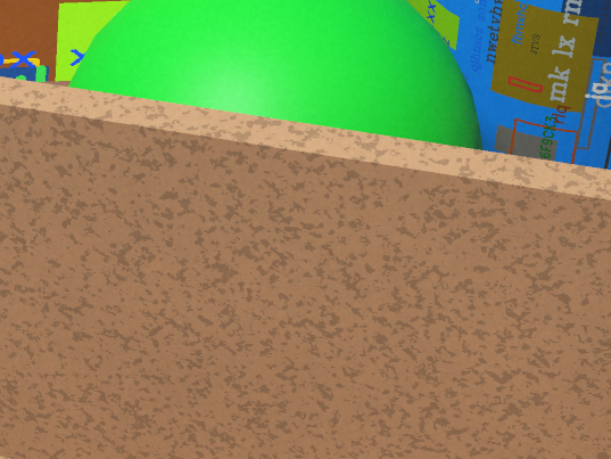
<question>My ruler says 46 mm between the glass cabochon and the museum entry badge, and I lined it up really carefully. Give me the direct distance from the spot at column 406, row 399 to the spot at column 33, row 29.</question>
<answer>~121 mm</answer>
